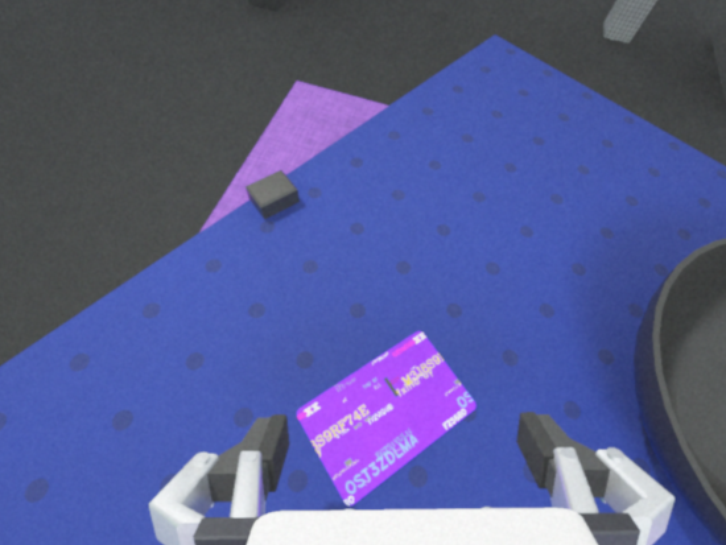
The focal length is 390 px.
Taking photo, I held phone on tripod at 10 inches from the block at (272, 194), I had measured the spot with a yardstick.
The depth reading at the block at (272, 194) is 10 inches.
